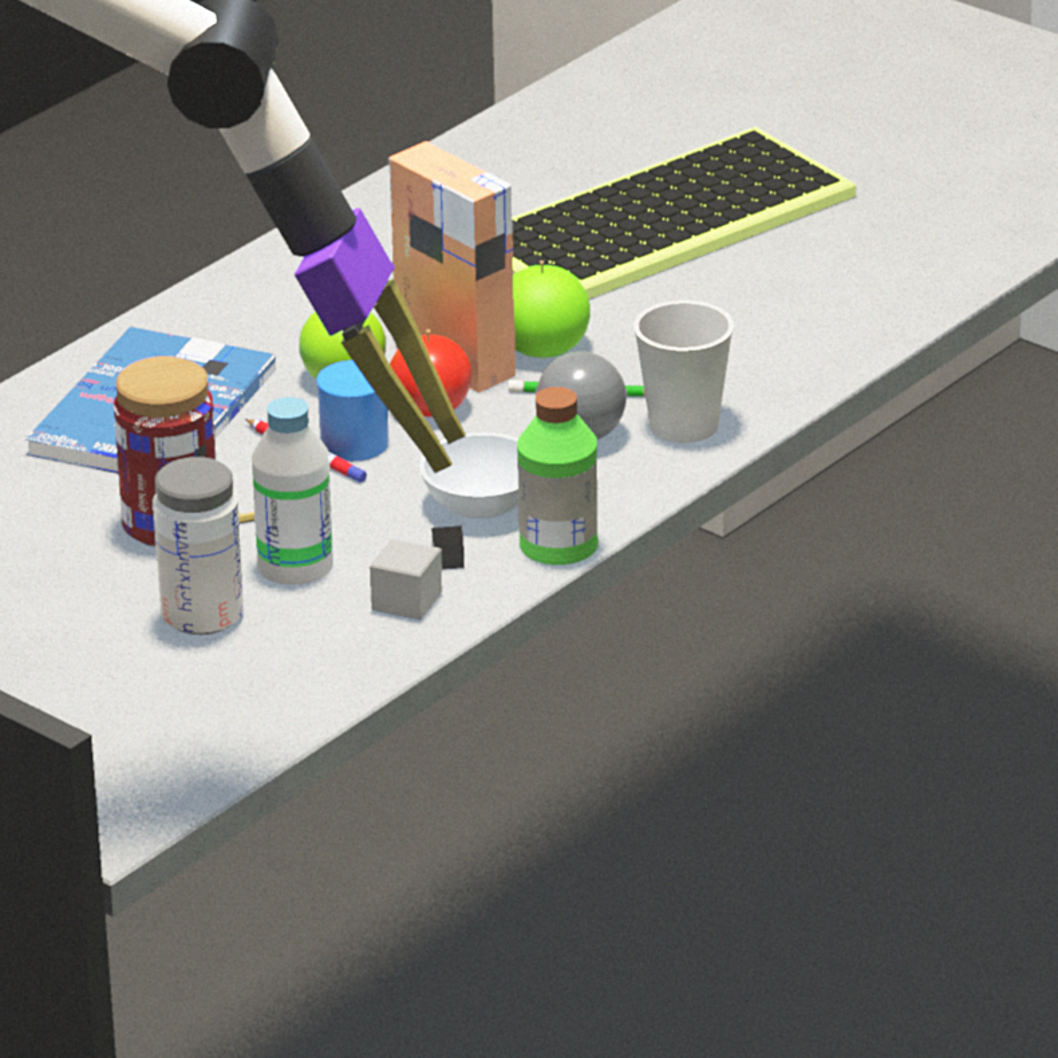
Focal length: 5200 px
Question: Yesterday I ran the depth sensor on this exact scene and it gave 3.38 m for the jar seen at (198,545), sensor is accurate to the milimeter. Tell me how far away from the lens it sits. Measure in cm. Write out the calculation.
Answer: Distance from the camera = 338.0 cm (given)
Answer: 338.0 cm
